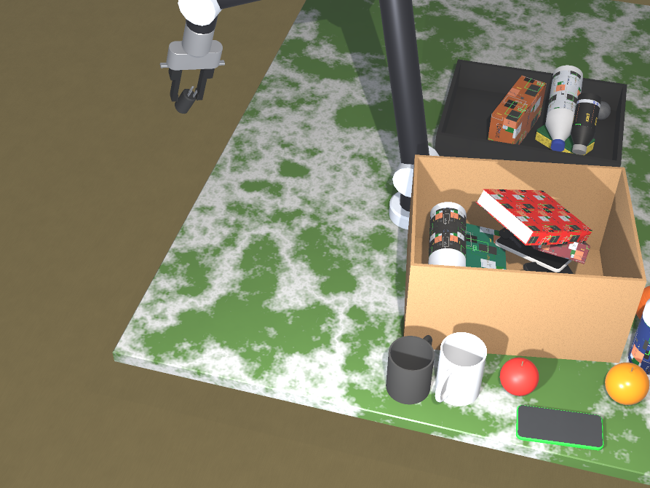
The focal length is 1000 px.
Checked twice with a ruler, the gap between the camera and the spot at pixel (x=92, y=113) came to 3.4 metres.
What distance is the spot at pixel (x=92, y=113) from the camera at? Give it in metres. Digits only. 3.4
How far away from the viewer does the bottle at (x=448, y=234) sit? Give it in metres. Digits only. 1.89
